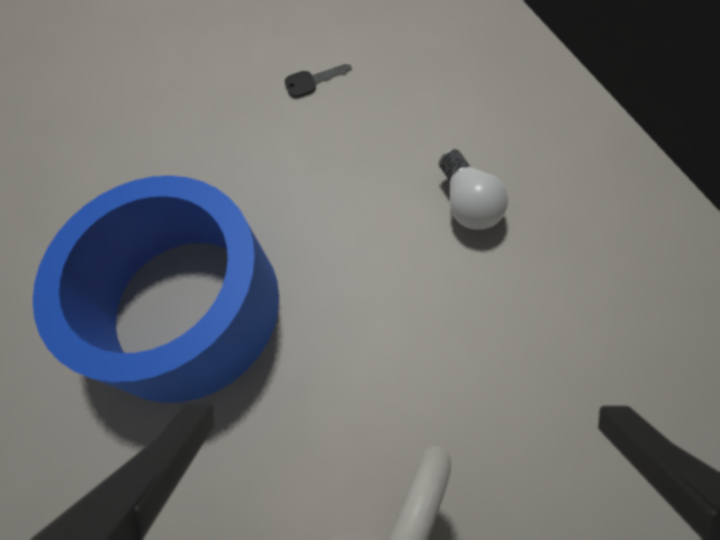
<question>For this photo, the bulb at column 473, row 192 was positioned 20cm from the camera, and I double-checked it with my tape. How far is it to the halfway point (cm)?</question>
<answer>10</answer>
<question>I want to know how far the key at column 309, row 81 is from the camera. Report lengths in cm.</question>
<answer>26</answer>
